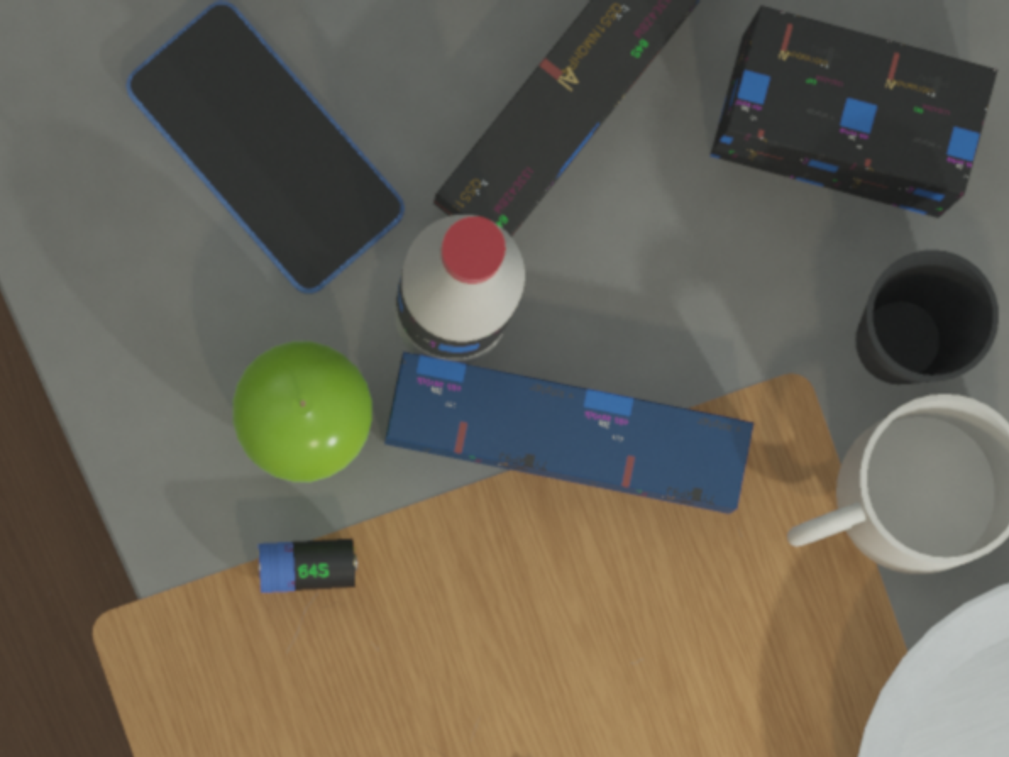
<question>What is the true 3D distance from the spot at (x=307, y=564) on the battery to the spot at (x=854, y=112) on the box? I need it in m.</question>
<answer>0.36</answer>
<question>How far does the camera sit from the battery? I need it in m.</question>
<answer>2.1</answer>
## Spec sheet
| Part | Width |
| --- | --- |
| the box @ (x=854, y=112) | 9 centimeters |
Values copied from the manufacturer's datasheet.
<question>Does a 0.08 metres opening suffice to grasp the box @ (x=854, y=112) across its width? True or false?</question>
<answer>False</answer>
